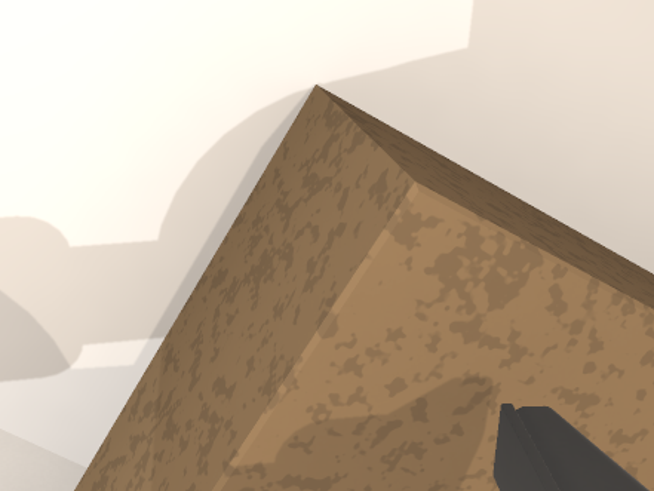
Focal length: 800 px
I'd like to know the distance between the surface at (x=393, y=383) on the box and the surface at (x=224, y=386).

It's about 0.029 m.

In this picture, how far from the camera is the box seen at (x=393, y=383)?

The camera is 0.119 m from the box seen at (x=393, y=383).

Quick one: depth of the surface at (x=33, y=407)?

The surface at (x=33, y=407) sits about 0.164 m away.

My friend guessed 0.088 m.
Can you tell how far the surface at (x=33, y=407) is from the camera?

Somewhere near 0.164 m.

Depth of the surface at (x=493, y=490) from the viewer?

It's about 0.134 m away.

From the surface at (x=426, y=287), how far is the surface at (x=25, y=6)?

Looks like 0.081 m.

